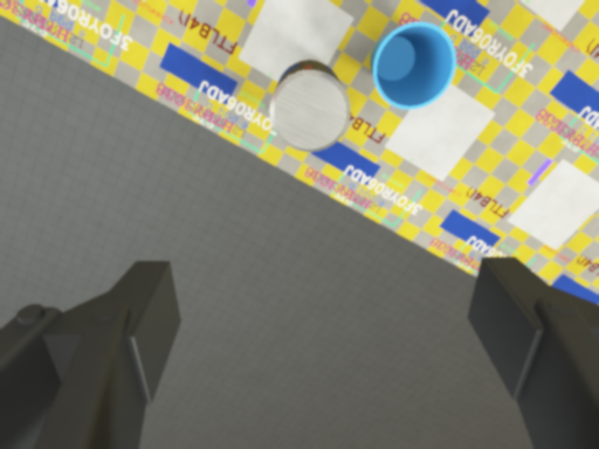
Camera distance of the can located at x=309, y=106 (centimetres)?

36.8

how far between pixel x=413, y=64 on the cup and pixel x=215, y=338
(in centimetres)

165.6

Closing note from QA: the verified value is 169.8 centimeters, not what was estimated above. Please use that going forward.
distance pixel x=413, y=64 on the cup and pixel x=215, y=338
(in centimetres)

169.8

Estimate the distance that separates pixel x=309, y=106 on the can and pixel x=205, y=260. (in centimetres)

142.5

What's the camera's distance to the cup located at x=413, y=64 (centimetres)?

46.1

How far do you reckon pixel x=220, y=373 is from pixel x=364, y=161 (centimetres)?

176.6

